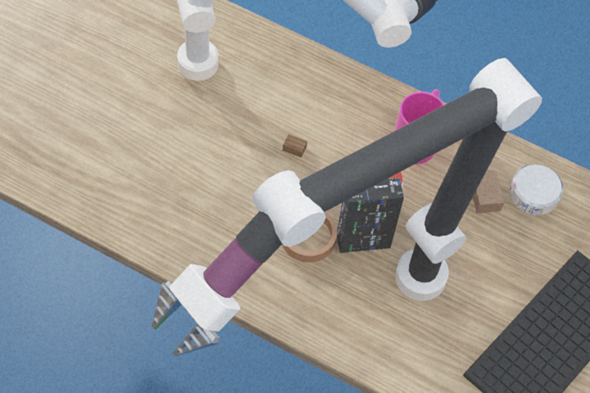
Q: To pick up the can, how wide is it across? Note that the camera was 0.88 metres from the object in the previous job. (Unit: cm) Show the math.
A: Depth ≈ 191.0 cm
Endpoints: (513, 178), (558, 200)
Span in pixels = sqrt((558 - 513)^2 + (200 - 178)^2) = 50 px
Focal length ≈ 1140 px
True span = depth * span in pixels / focal length = 191.0 * 50 / 1140 = 8.4 cm
